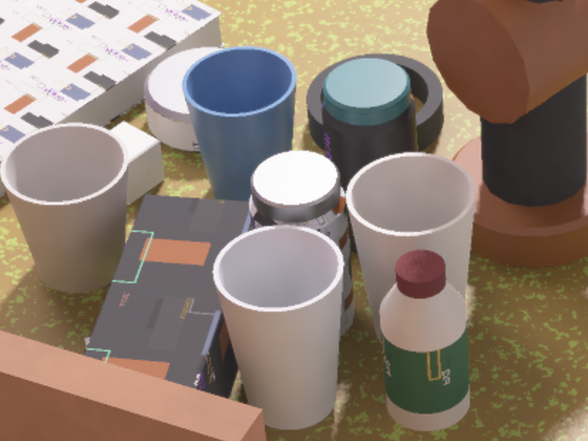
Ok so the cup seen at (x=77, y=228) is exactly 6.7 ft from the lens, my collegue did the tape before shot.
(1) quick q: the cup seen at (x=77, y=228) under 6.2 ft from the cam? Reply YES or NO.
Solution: NO.
